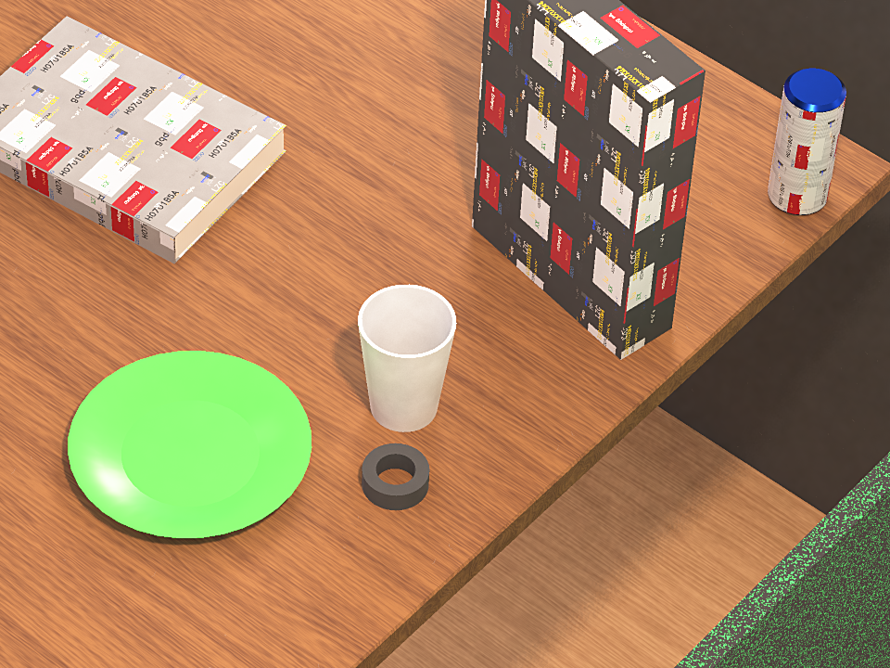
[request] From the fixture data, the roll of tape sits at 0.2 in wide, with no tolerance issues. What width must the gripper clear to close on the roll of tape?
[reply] Roughly 0.2 feet. The 0.2 in figure must have the wrong number or unit.
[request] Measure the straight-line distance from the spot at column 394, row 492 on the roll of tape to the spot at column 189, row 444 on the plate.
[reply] About 0.6 feet.
